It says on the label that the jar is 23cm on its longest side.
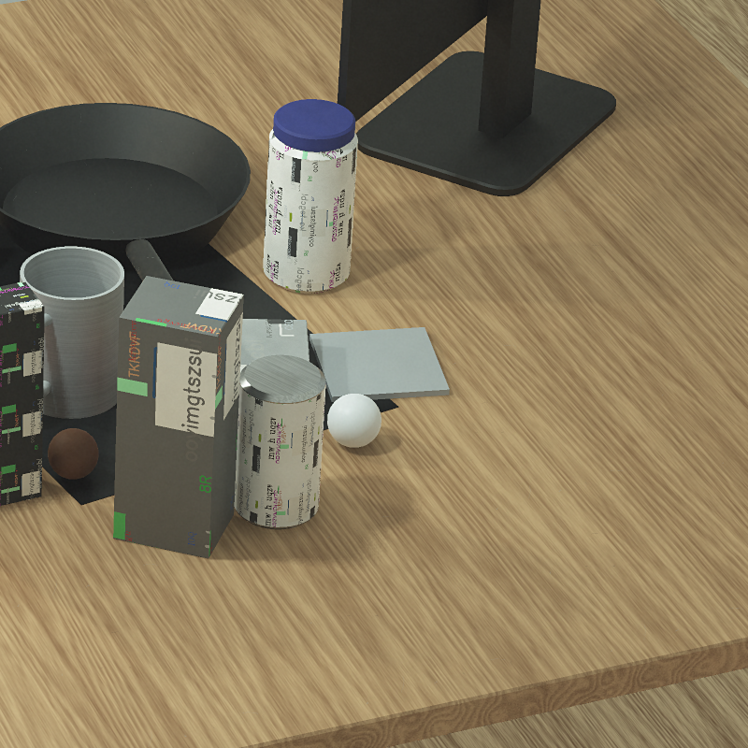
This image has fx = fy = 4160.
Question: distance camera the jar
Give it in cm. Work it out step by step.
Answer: Actual size = 23.0 cm, as given
Opposite edges: (304, 293), (315, 99)
Size in the image = sqrt((315 - 304)^2 + (293 - 99)^2) = 194 px
Distance = focal length * actual size / size in the image = 4160 * 23.0 / 194 = 493.2 cm
